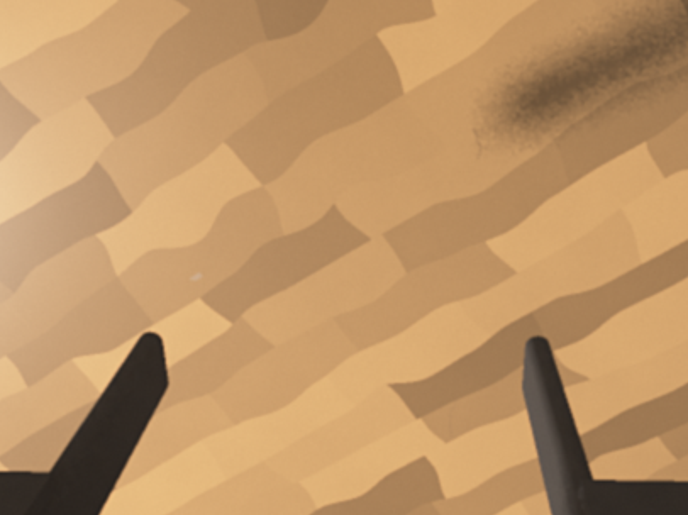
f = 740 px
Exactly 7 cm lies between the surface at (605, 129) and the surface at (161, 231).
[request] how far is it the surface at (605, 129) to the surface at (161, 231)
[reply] 7 cm
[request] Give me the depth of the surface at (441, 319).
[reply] about 12.3 cm
